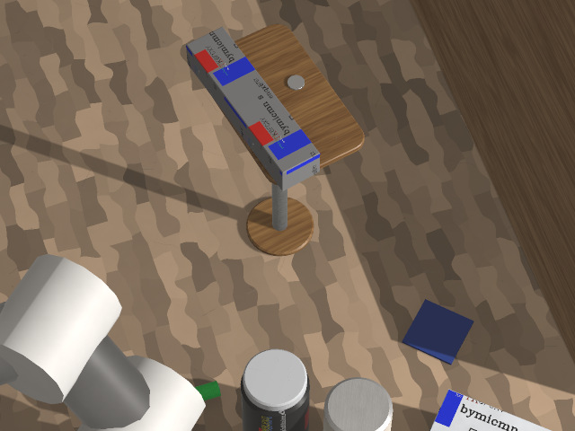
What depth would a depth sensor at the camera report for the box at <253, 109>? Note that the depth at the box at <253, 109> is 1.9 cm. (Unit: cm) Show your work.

1.9 cm can't be right, so I'll go by the picture.
Real size ≈ 5.5 cm
Opposite edges: (232, 123), (273, 93)
Apparent size = sqrt((273 - 232)^2 + (123 - 93)^2) = 51 px
Focal length ≈ 1780 px
Depth = focal length * real size / apparent size = 1780 * 5.5 / 51 = 192.0 cm
